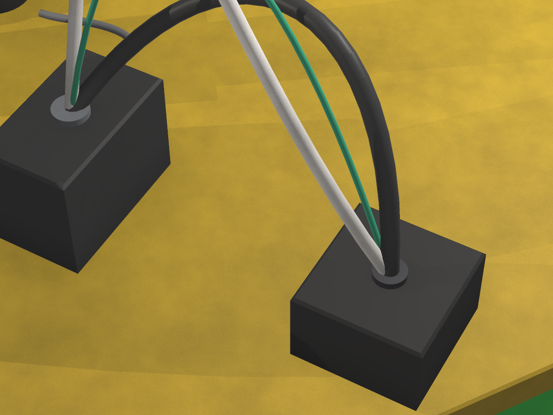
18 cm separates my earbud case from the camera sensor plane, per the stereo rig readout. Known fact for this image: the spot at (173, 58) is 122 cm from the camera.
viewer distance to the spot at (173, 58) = 122 cm
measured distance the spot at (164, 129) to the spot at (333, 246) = 18 cm
